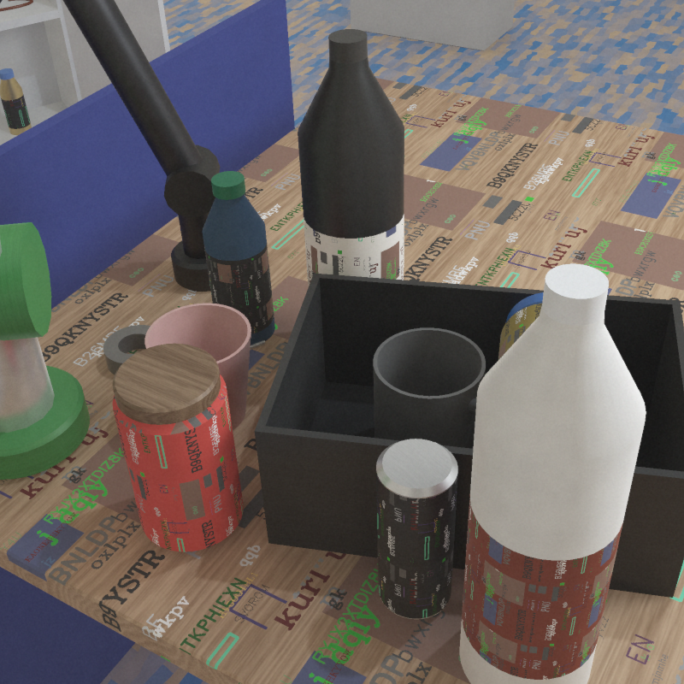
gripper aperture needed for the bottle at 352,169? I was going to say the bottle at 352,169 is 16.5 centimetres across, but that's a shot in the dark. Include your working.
Depth ≈ 77.6 cm
Endpoints: (299, 160), (404, 153)
Apparent span = sqrt((404 - 299)^2 + (160 - 153)^2) = 105 px
Focal length ≈ 950 px
True span = depth * apparent span / focal length = 77.6 * 105 / 950 = 8.6 cm
